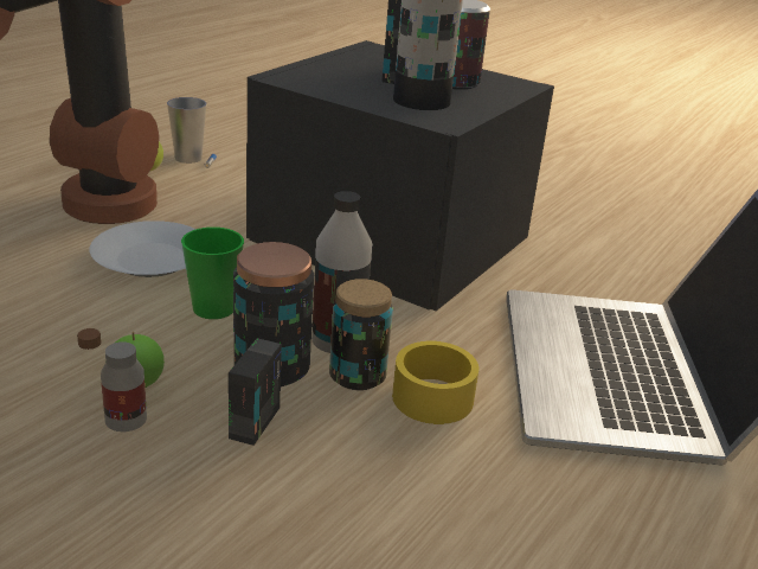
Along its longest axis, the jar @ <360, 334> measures 4.9 inches.
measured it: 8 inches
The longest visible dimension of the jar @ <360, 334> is 8 inches.
